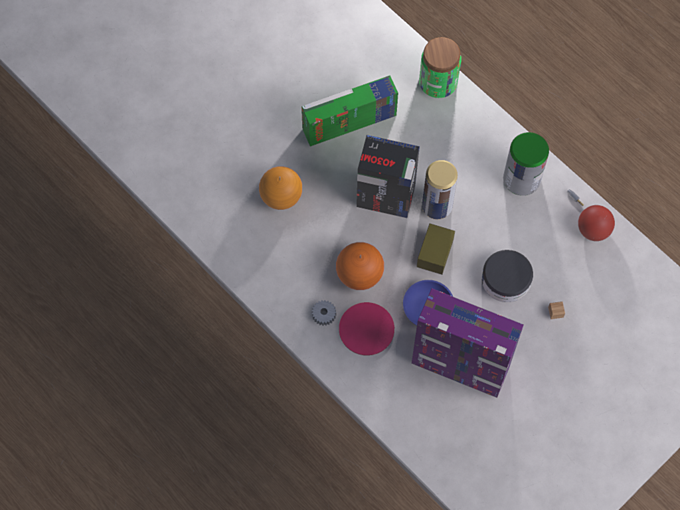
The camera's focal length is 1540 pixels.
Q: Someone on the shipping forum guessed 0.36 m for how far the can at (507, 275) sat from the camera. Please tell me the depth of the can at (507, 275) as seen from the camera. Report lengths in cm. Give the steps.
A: Physical size ≈ 8.4 cm
Edges: (482, 269), (531, 282)
Size in pixels = √((531 - 482)² + (282 - 269)²) = 51 px
Depth = focal length · physical size / size in pixels = 1540 · 8.4 / 51 = 253.6 cm
